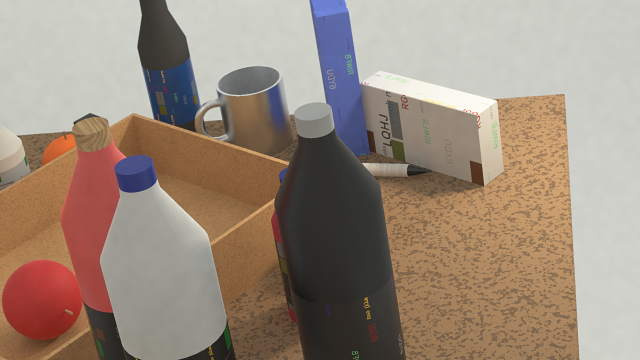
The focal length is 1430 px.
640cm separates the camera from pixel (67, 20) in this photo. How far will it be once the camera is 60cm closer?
That would be 580cm.
